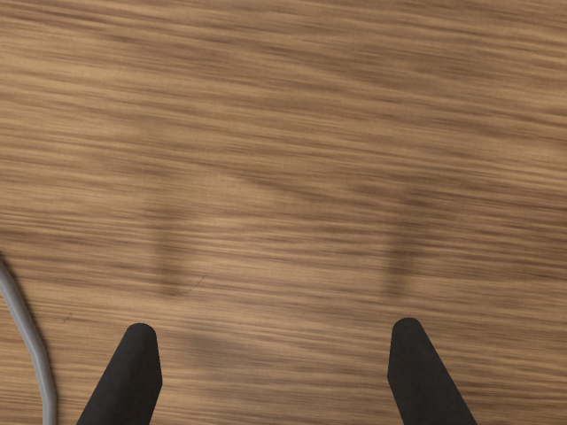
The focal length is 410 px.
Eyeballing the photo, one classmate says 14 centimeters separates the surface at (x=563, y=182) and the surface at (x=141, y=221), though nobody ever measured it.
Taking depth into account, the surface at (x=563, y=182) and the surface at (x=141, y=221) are 12.2 centimeters apart.
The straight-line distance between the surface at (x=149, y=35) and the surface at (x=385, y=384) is 13.3 centimeters.
